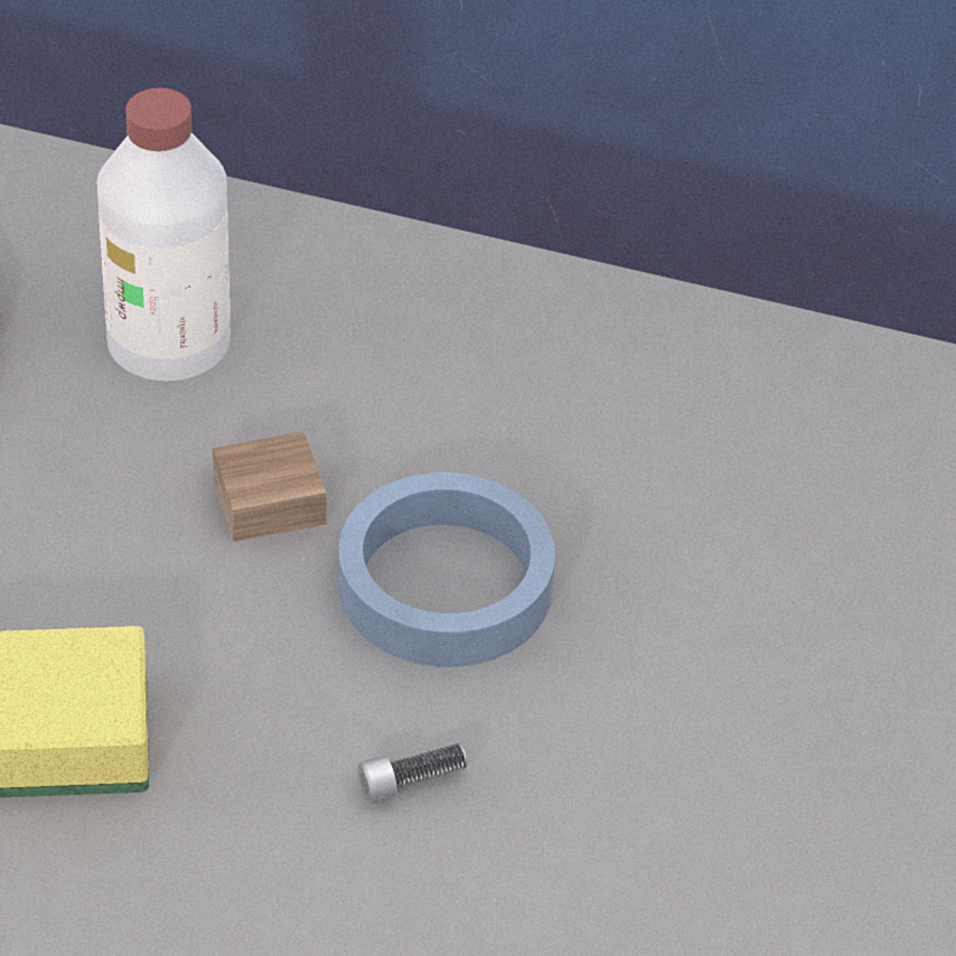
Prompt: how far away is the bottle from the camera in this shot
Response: Roughly 1.47 m.

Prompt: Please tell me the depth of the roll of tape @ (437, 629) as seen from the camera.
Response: I'd say 1.39 m.

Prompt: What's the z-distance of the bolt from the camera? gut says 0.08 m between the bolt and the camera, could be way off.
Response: Estimated at 1.35 m.

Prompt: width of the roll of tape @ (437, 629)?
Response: About 0.1 m.

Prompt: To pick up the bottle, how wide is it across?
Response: The bottle: about 0.06 m.

